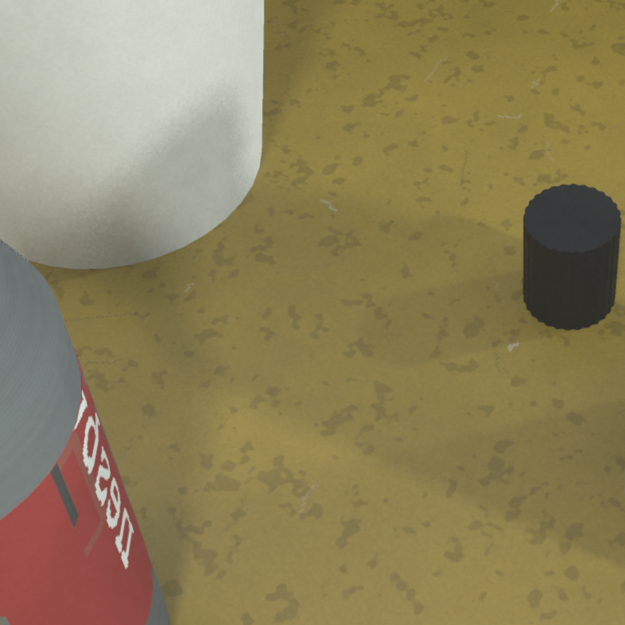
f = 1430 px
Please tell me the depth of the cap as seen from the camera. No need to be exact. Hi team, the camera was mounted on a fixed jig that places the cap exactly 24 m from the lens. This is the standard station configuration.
It looks closer to 24 centimeters, so I'd double-check that 24 m.
